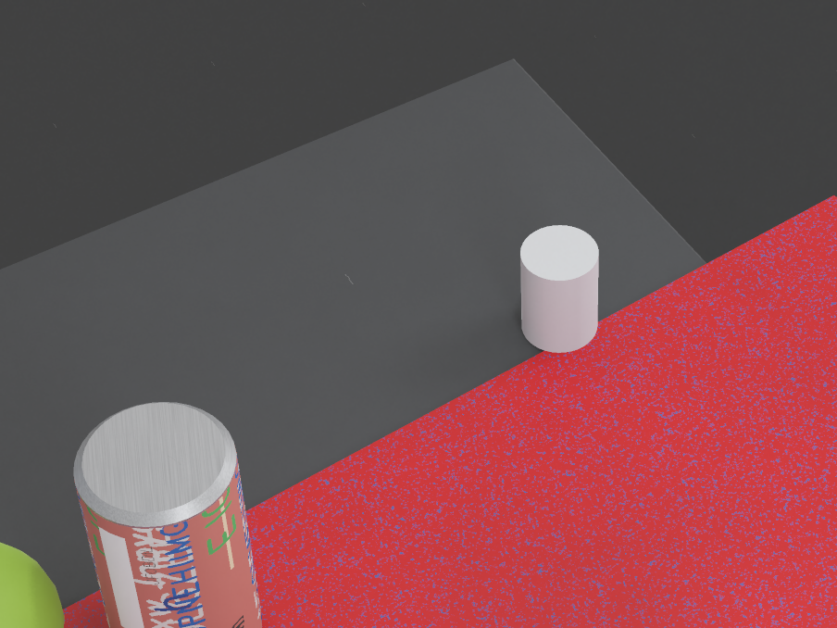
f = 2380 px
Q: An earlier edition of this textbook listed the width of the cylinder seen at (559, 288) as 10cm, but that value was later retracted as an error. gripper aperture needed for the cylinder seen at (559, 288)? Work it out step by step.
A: Distance ≈ 113.7 cm
Edge pixels: (521, 288), (597, 288)
Size in the image = 597 - 521 = 76 px
Actual size = distance · size in the image / focal length = 113.7 · 76 / 2380 = 3.6 cm
